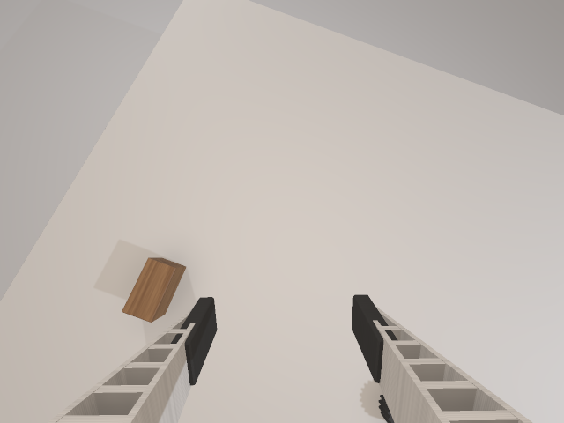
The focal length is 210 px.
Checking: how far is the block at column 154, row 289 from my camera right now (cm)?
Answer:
21 cm
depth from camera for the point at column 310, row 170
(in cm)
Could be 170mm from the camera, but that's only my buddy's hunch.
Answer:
28.4 cm
